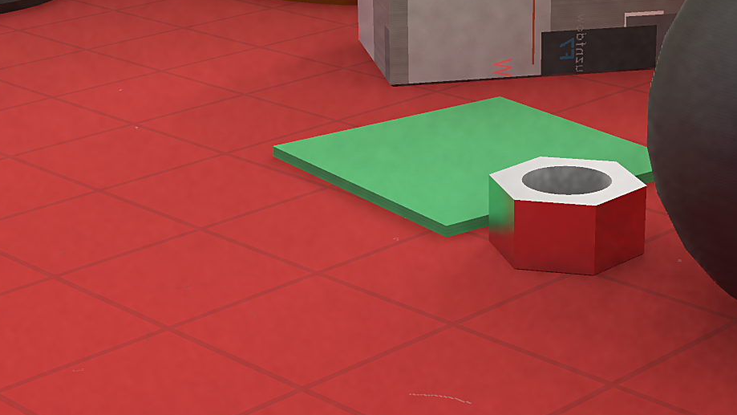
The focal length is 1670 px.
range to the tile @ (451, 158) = 36 cm
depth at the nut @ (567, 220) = 29.9 cm
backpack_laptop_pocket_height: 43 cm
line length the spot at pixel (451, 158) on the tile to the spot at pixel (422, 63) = 6.8 cm
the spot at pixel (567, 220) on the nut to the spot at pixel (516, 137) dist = 7.6 cm
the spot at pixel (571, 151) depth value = 36.3 cm
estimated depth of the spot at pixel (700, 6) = 25.6 cm
